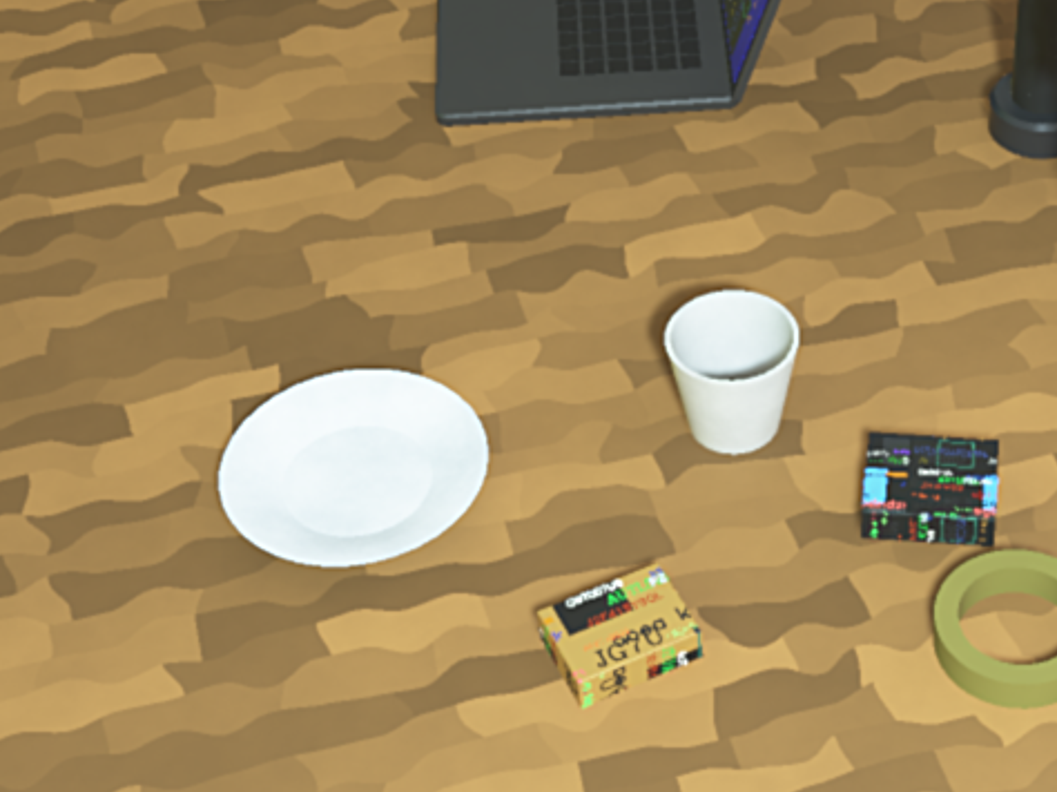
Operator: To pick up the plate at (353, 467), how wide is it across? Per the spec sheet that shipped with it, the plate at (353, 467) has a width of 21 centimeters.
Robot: 21 centimeters
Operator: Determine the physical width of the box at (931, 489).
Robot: 10 centimeters
